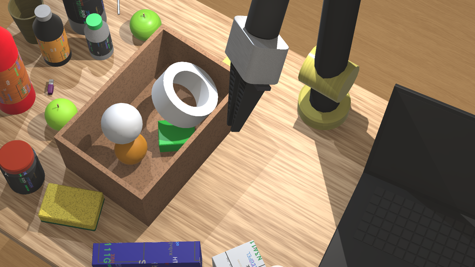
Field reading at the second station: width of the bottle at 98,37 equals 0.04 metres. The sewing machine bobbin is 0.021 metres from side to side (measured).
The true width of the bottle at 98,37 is 0.04 metres.
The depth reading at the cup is 1.49 metres.
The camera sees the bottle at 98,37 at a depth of 1.44 metres.
